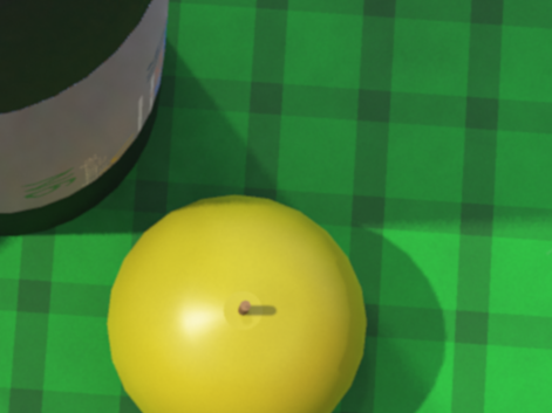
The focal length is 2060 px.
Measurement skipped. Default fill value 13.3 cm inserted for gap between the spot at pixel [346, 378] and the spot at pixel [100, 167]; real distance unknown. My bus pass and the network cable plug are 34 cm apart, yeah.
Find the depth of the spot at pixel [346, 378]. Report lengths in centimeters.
51.6 cm
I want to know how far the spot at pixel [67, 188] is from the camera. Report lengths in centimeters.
51.1 cm
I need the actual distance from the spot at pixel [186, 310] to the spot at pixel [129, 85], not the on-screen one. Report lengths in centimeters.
6.9 cm
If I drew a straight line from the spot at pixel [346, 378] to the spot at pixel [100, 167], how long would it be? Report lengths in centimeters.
8.1 cm
